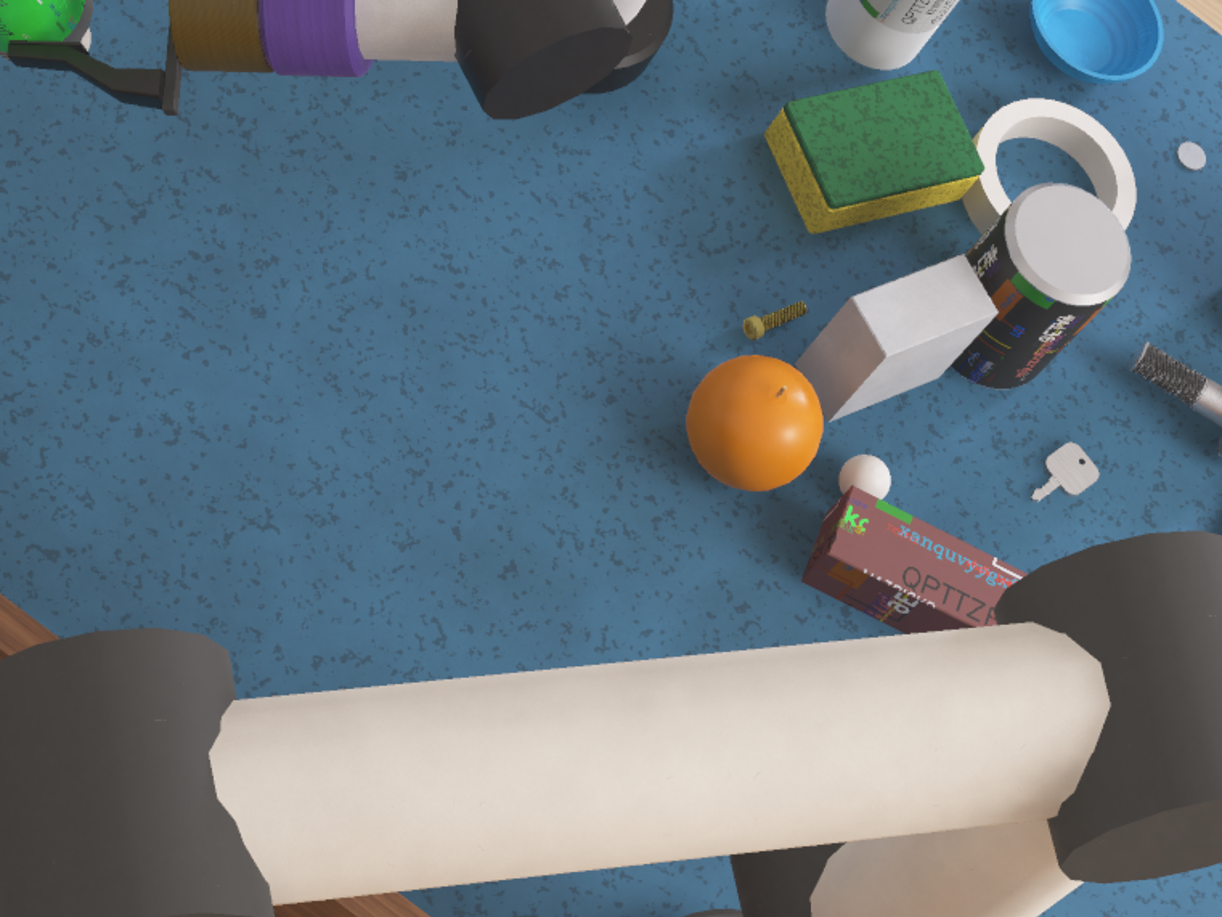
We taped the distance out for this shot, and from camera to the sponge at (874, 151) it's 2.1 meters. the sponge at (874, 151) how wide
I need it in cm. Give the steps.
Distance from the camera = 210.0 cm, as given
Endpoints: (859, 88), (889, 216)
Apparent size = √((889 - 859)² + (216 - 88)²) = 131 px
Focal length ≈ 3740 px
True size = distance from the camera × apparent size / focal length = 210.0 × 131 / 3740 = 7.4 cm
